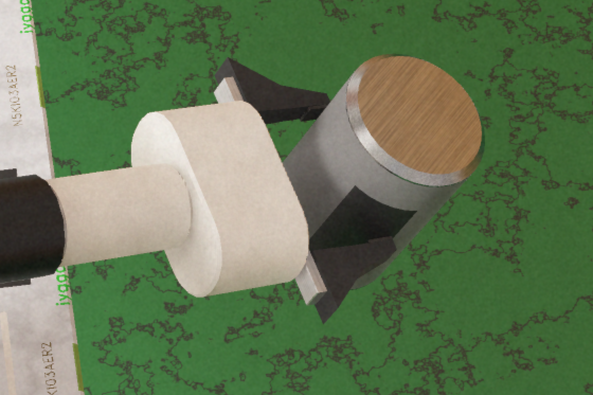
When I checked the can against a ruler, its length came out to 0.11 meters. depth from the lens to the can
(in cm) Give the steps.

Real size = 11.0 cm, as given
Opposite edges: (309, 237), (452, 79)
Size in the image = sqrt((452 - 309)^2 + (237 - 79)^2) = 213 px
Focal length: about 2730 px
Depth = focal length * real size / size in the image = 2730 * 11.0 / 213 = 141.0 cm
